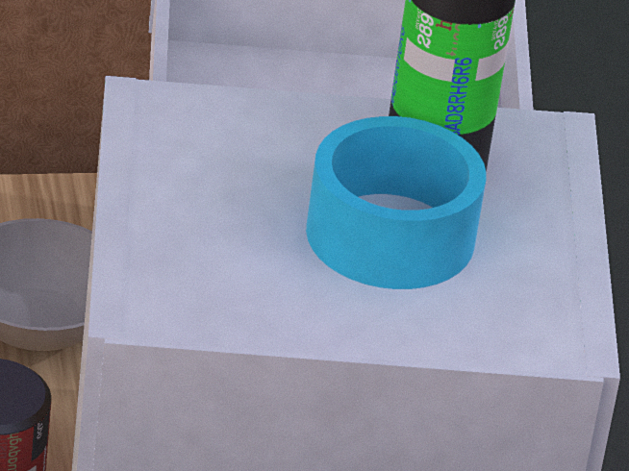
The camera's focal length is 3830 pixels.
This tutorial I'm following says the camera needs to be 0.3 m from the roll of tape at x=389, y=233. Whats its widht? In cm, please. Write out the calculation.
Distance ≈ 209.4 cm
Edges: (311, 190), (479, 214)
Span in the image = √((479 - 311)² + (214 - 190)²) = 170 px
Actual span = distance × span in the image / focal length = 209.4 × 170 / 3830 = 9.3 cm
